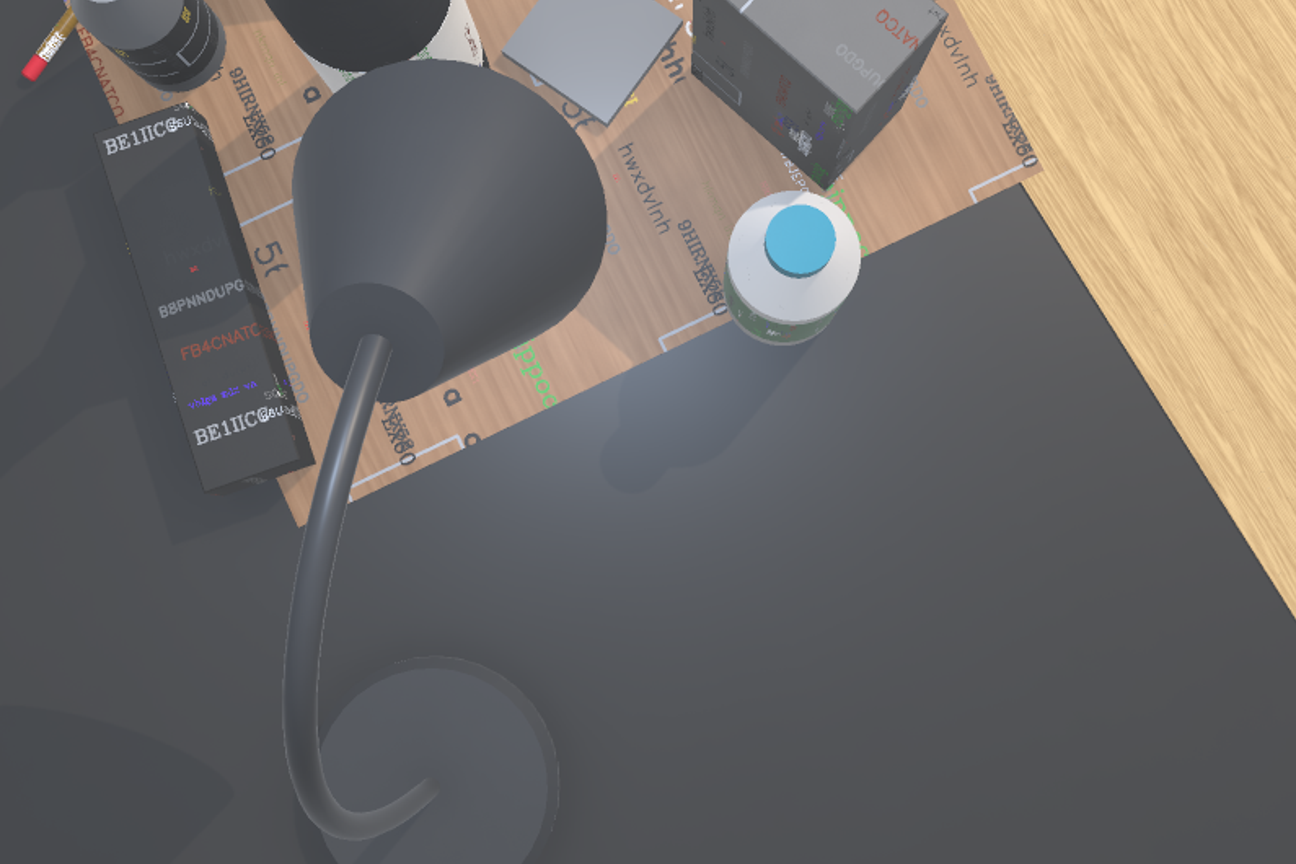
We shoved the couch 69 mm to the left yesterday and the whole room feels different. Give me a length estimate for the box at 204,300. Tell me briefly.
Approximately 191 mm.
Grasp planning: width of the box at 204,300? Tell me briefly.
Maybe 53 mm.
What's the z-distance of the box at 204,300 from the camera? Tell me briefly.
Somewhere near 813 mm.
